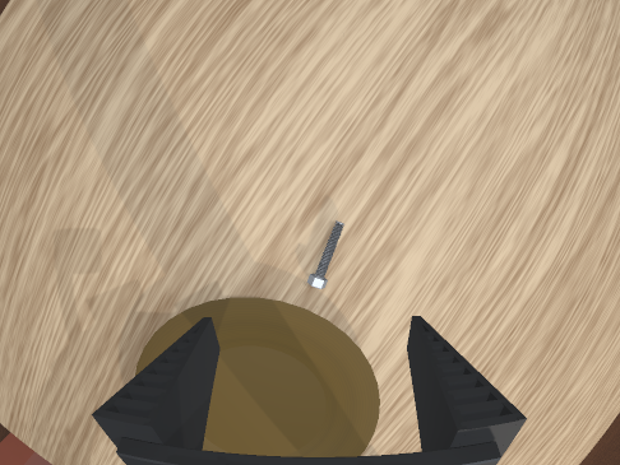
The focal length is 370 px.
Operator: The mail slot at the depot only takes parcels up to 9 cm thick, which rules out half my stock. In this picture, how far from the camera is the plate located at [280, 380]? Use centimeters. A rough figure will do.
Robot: approximately 36 cm
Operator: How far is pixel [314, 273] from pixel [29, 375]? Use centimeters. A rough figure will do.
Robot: approximately 39 cm
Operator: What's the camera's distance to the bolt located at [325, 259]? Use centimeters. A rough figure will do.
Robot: approximately 34 cm
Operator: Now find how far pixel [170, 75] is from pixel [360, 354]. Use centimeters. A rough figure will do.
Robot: approximately 33 cm
